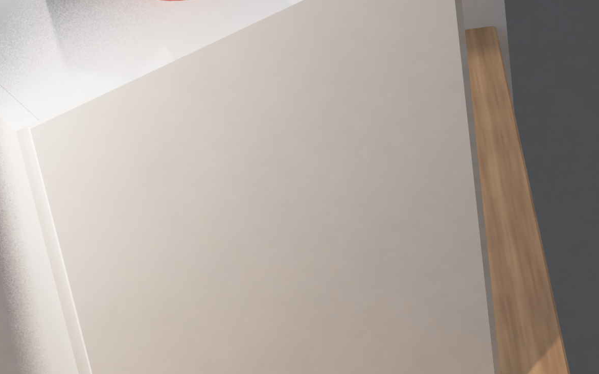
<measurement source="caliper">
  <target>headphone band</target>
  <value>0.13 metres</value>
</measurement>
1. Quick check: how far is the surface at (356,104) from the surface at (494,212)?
Approx. 0.45 metres
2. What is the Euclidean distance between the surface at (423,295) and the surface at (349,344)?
Approx. 0.07 metres
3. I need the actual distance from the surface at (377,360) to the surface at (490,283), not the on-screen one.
Approx. 0.11 metres
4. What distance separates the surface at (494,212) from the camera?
Approx. 1.88 metres
